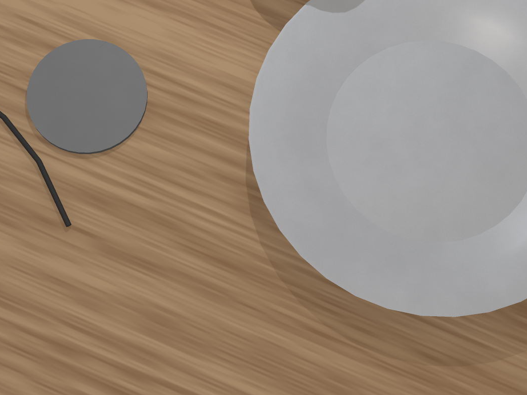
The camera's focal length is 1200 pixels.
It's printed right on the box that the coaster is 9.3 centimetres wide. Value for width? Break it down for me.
True size ≈ 9.3 cm, as given
There's nothing to calculate: the width is 9.3 cm.
